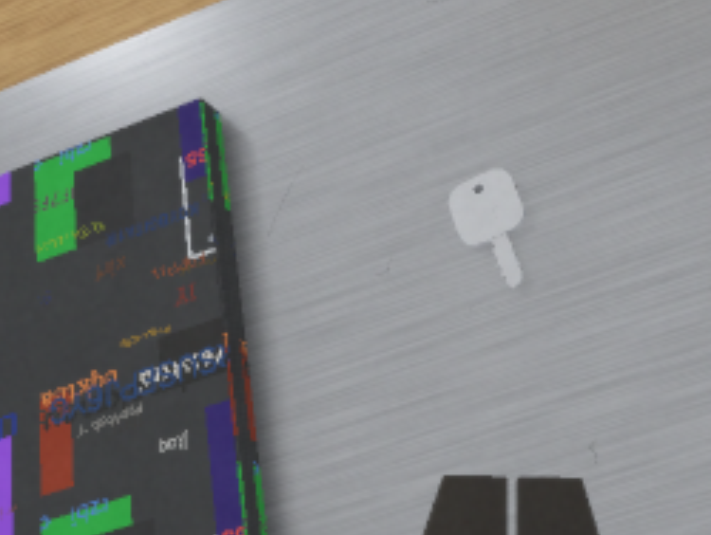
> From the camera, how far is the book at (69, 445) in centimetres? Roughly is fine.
45 centimetres
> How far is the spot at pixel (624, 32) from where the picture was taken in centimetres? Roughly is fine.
42 centimetres
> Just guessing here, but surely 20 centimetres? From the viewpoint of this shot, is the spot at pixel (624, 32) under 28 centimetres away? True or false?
False
